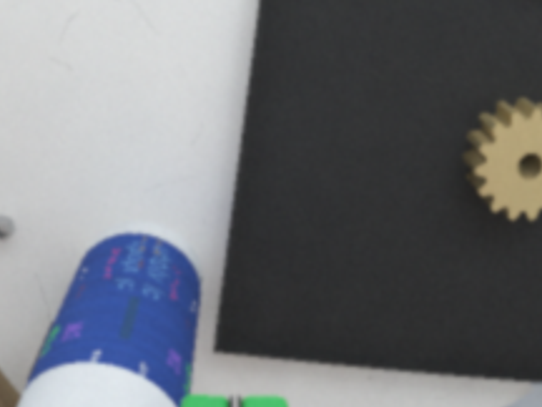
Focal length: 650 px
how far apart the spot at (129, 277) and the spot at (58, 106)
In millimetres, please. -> 99 mm.
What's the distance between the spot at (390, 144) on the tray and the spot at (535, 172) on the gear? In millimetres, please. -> 78 mm.
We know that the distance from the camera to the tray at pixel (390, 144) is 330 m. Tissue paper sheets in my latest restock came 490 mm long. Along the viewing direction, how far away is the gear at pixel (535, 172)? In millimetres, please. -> 321 mm.
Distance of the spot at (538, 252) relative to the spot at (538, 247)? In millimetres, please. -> 3 mm.
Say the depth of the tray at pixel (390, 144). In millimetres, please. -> I think there's been a mix-up: it looks like 331 mm, not 330 m.
